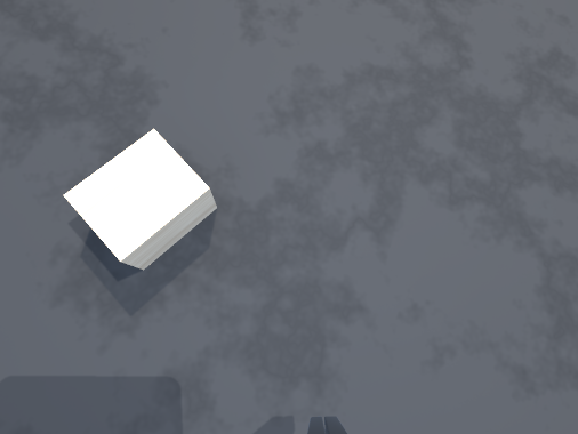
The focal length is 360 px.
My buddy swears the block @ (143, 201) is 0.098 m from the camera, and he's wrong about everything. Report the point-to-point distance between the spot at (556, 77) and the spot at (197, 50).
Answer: 0.198 m
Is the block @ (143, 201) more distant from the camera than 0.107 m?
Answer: yes
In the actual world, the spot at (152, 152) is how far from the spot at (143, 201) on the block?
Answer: 0.02 m
